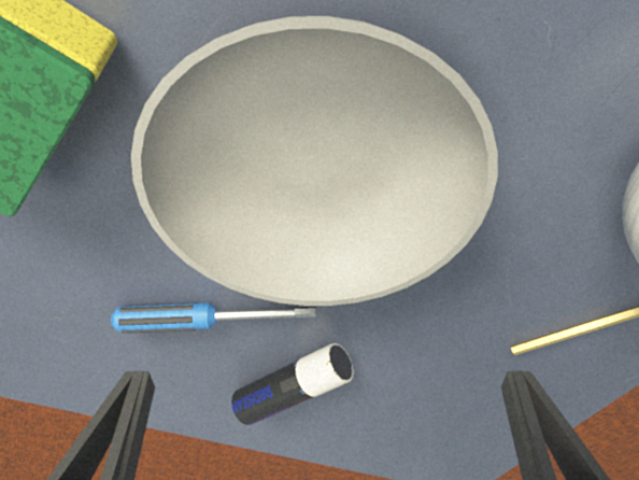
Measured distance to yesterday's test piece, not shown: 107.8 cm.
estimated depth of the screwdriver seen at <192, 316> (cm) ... 27.8
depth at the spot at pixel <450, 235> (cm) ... 21.8
